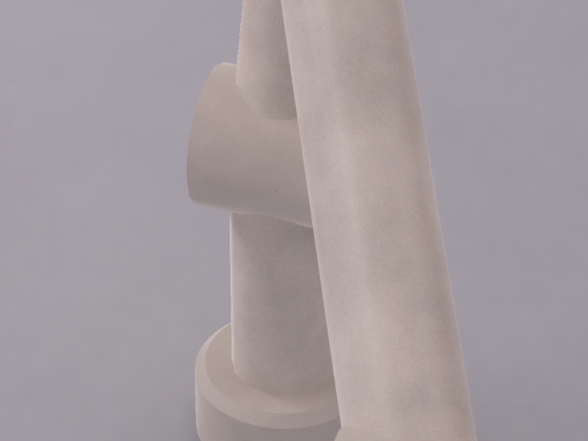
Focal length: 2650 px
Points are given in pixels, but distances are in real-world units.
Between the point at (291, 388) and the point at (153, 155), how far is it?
approx. 212 mm
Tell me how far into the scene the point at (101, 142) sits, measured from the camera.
approx. 1180 mm
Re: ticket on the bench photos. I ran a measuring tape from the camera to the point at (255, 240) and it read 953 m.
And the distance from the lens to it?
Roughly 953 mm. The 953 m figure must have the wrong number or unit.
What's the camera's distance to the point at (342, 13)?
approx. 849 mm
